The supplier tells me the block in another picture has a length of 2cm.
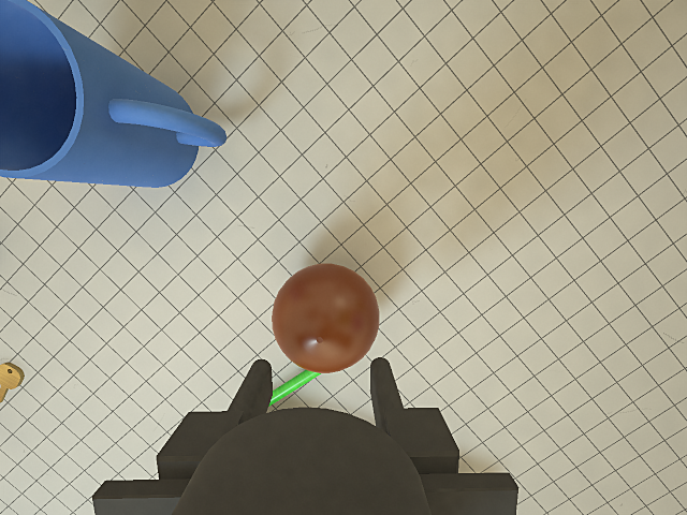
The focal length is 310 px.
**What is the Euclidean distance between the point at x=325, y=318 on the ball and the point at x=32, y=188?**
about 24cm

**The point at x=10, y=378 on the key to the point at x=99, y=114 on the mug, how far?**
about 26cm

